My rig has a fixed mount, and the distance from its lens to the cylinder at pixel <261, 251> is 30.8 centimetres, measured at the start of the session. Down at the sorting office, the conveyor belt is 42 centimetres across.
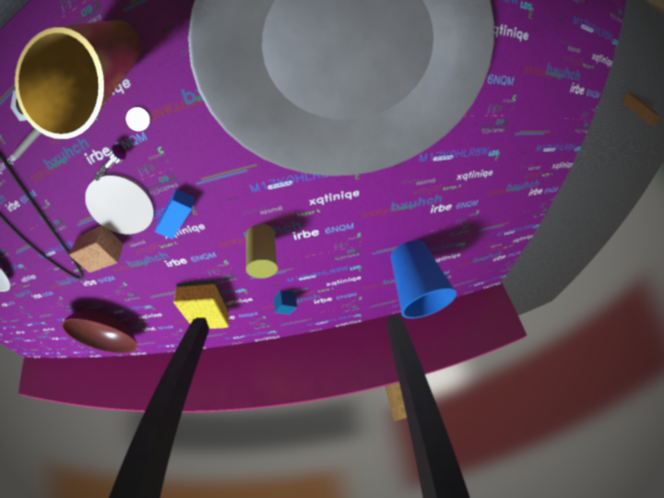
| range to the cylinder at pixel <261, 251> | 30.8 centimetres |
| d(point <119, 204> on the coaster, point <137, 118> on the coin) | 11.1 centimetres |
